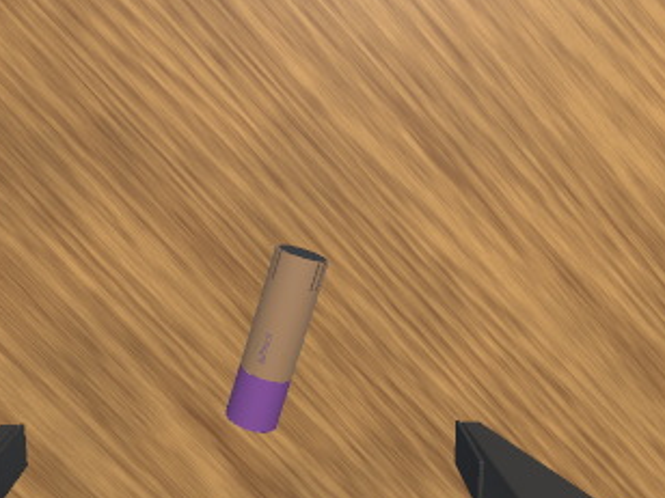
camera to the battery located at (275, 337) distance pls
10 inches
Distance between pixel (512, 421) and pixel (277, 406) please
3.9 inches
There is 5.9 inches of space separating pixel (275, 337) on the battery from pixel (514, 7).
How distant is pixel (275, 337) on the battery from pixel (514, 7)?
5.9 inches
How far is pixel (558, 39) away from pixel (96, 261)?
7.6 inches
